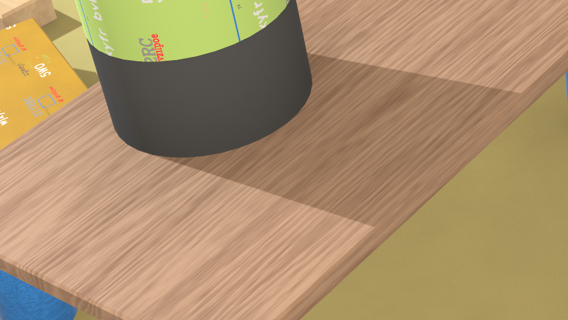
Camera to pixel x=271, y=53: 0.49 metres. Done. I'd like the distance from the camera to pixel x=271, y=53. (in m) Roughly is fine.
0.49 metres
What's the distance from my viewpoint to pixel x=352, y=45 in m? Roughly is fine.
0.54 metres
